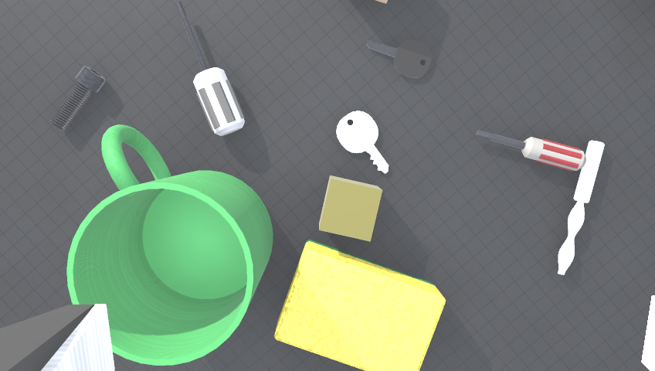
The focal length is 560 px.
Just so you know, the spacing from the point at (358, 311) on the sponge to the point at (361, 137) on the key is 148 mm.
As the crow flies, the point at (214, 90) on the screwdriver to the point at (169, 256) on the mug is 152 mm.
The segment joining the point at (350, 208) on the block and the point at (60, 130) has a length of 262 mm.
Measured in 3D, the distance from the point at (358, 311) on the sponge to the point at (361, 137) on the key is 148 mm.
